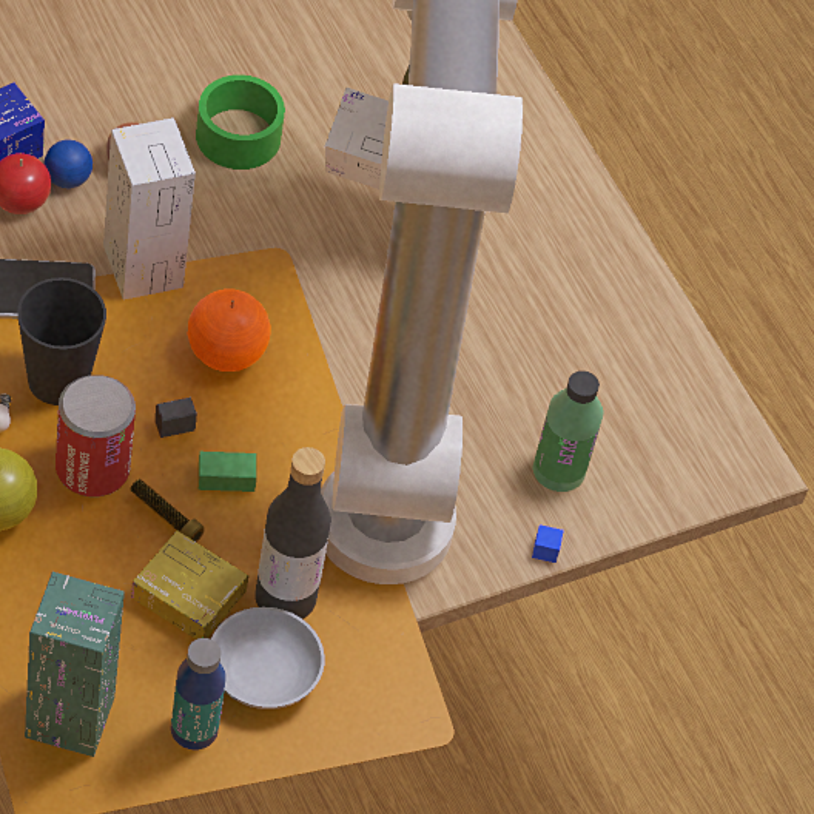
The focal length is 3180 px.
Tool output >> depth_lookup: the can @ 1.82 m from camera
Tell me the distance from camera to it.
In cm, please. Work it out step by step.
Depth = 182.0 cm (from the question)
So the depth is 182.0 cm.
